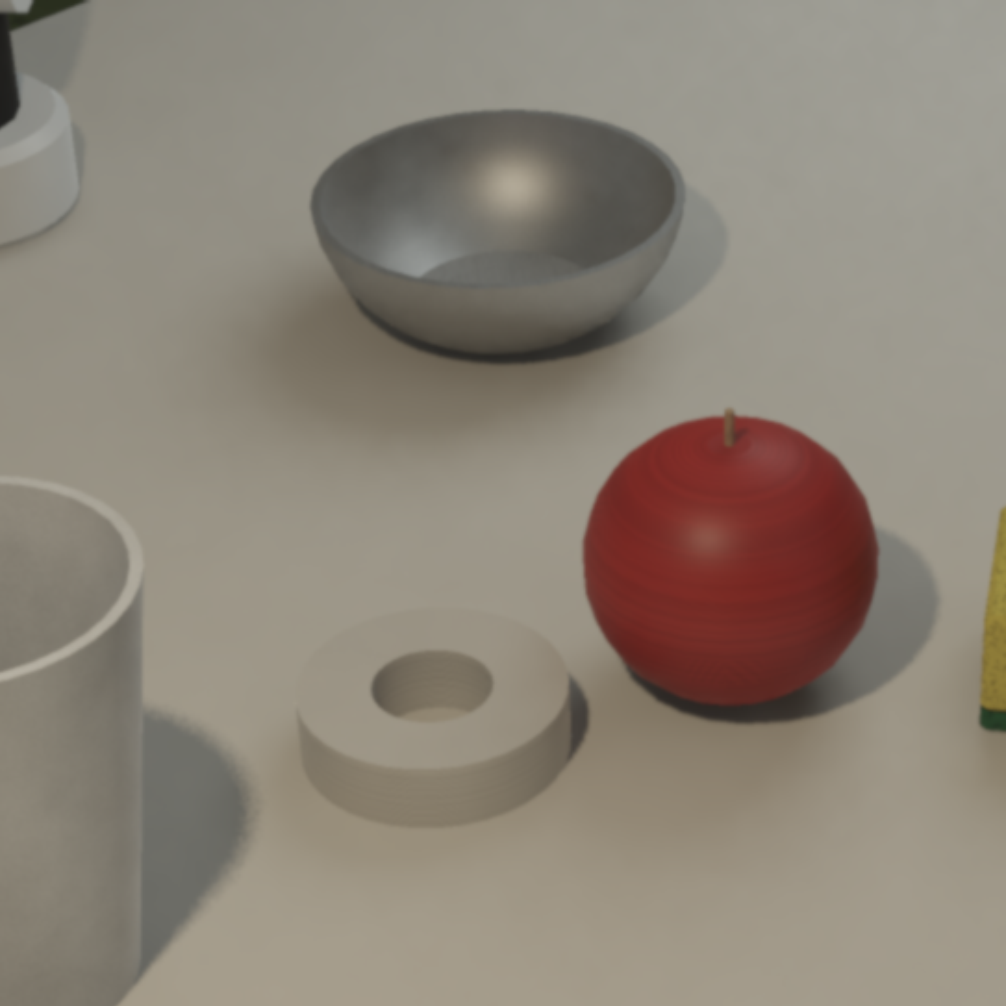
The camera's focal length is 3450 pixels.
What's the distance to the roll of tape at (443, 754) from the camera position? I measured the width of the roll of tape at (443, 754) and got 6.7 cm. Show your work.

Physical span ≈ 6.7 cm (your figure)
Opposite edges: (297, 717), (569, 717)
Span in the image = 569 - 297 = 272 px
Distance from the camera = focal length × physical span / span in the image = 3450 × 6.7 / 272 = 85.0 cm
